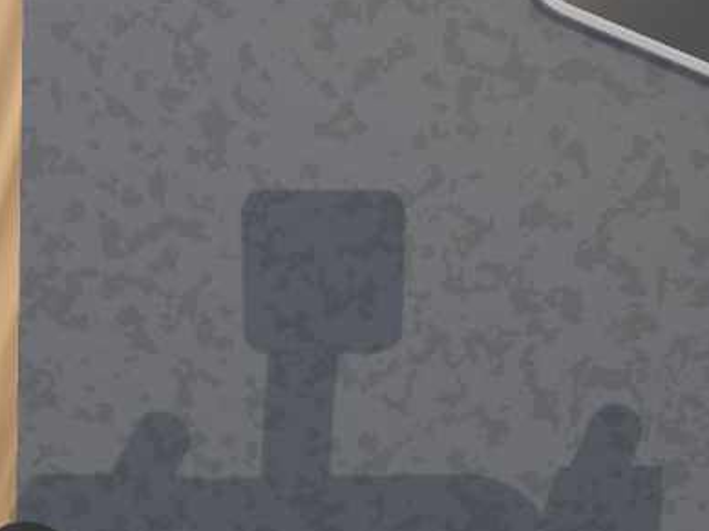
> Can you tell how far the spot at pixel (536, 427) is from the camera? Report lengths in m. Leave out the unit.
0.191
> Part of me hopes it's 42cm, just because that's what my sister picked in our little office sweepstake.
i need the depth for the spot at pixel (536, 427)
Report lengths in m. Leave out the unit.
0.191
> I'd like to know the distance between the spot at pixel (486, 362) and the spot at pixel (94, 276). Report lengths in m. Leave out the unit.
0.091
